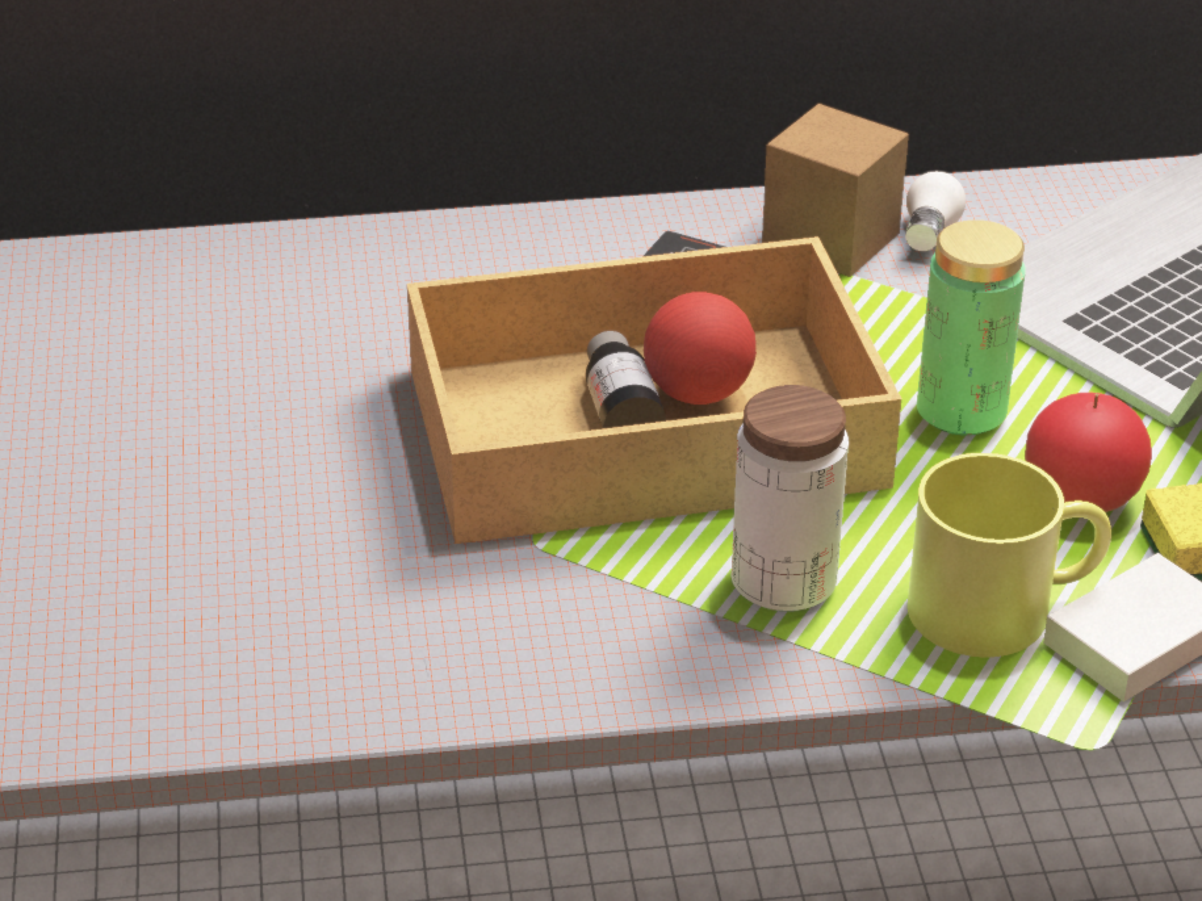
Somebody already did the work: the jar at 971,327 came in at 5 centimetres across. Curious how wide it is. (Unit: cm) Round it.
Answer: 5 centimetres
